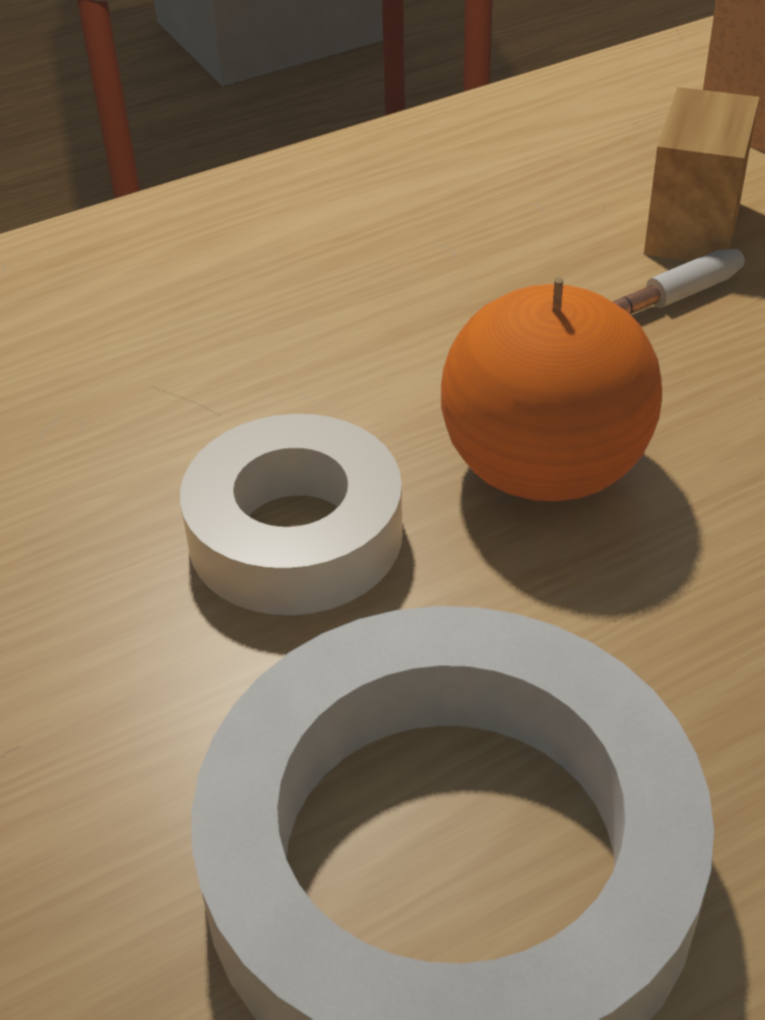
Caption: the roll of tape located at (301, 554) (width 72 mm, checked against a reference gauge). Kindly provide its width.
72 mm
